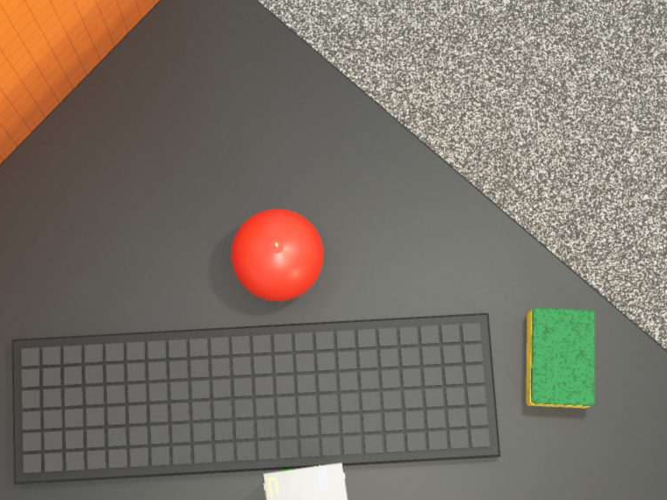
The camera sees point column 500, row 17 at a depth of 198.8 centimeters.
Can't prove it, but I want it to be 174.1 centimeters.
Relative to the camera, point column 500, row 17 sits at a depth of 198.8 centimeters.
